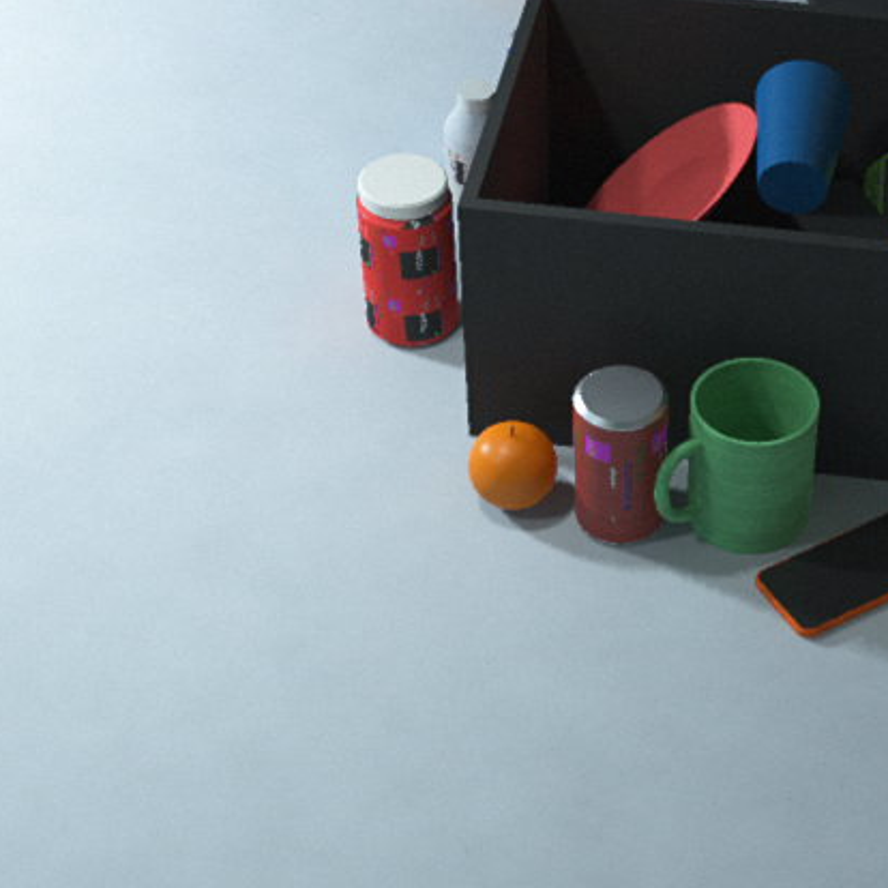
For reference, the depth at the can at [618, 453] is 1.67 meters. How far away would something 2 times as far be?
3.34 meters
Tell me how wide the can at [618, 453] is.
0.07 meters
